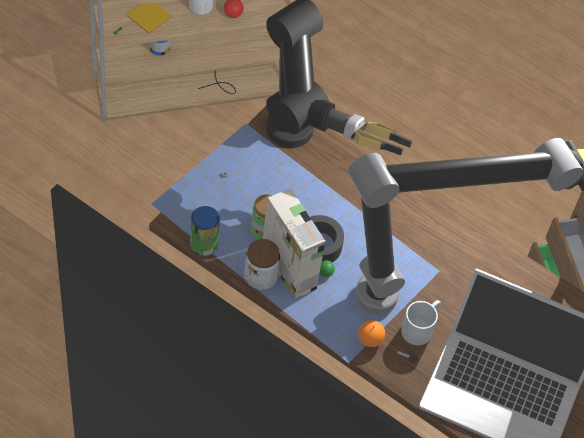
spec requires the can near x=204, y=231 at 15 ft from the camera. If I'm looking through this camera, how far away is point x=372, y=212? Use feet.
10.3 ft
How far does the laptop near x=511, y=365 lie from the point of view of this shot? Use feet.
11.3 ft
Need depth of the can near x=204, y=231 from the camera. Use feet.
11.3 ft
